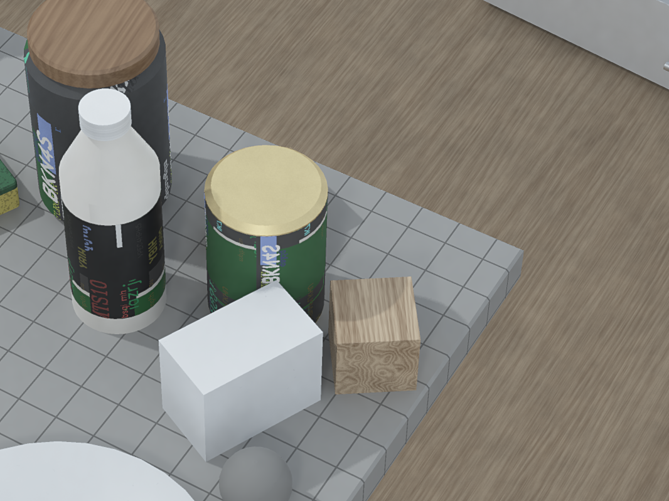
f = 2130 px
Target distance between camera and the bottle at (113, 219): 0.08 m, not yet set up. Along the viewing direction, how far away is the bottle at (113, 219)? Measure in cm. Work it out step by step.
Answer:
True span ≈ 5.9 cm
Endpoints: (62, 214), (161, 208)
Span in pixels = √((161 - 62)² + (214 - 208)²) = 99 px
Distance = focal length · true span / span in pixels = 2130 · 5.9 / 99 = 126.9 cm
